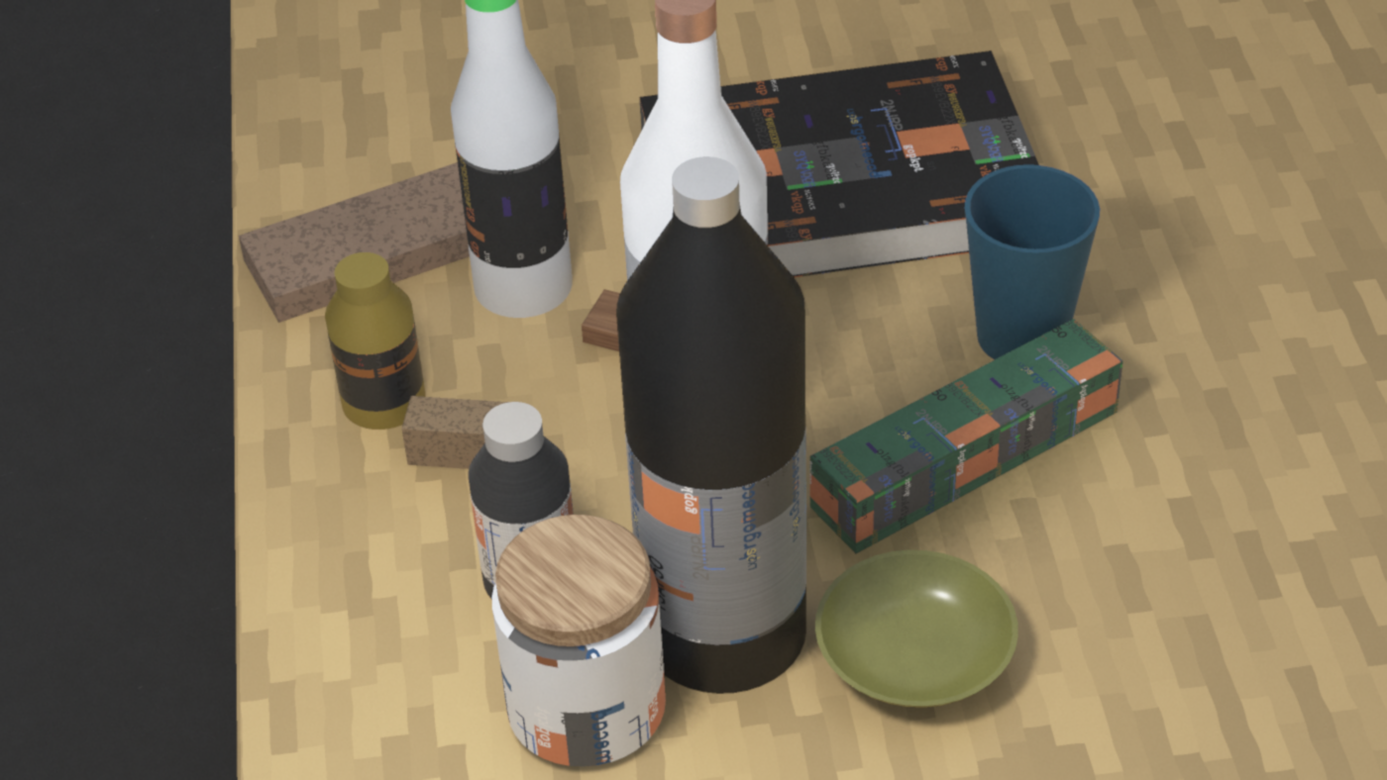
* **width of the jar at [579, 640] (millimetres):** 79
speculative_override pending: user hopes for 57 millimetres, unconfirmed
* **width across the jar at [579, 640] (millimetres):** 79
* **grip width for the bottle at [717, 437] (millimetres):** 85
